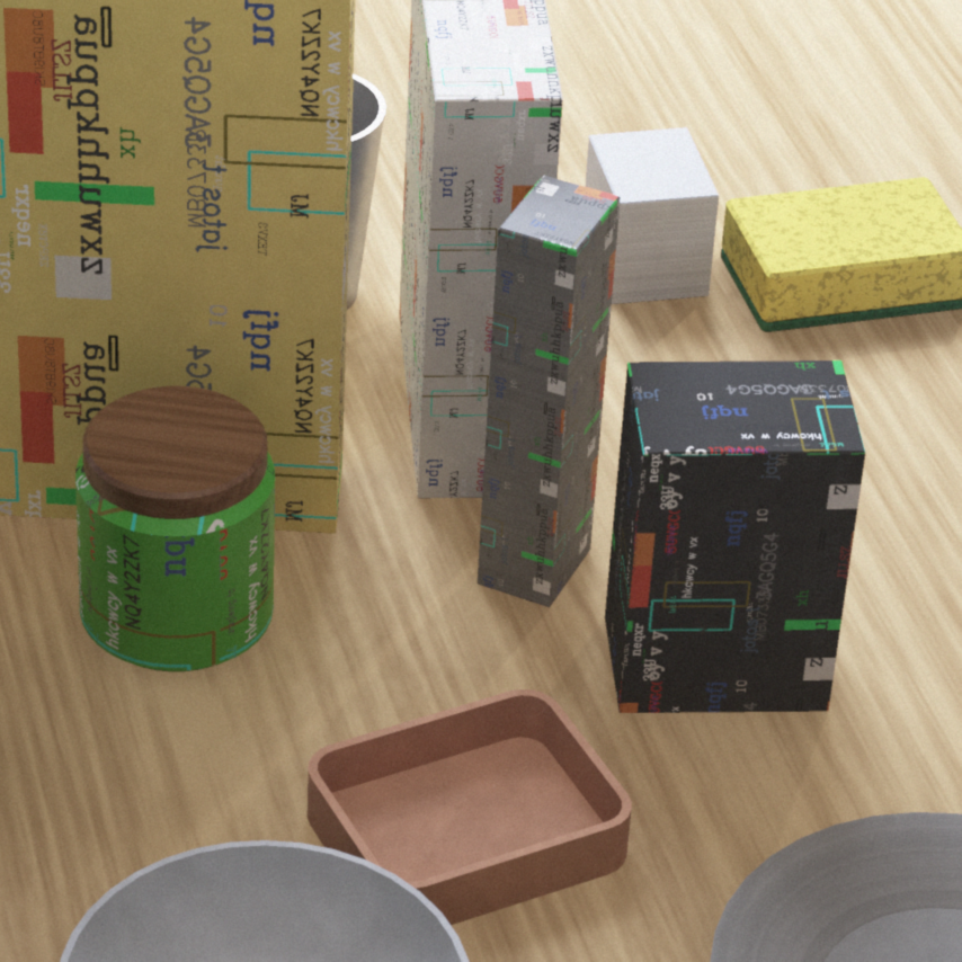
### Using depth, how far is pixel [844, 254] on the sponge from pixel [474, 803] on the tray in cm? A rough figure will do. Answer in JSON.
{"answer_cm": 43}

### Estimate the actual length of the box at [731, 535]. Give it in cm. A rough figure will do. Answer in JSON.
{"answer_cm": 16}

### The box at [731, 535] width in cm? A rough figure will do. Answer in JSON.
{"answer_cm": 11}

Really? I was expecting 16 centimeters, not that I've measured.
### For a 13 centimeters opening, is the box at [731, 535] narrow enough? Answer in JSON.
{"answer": true}

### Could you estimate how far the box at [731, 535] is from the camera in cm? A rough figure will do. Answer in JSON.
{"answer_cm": 151}

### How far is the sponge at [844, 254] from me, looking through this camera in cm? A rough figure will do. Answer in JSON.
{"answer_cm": 180}

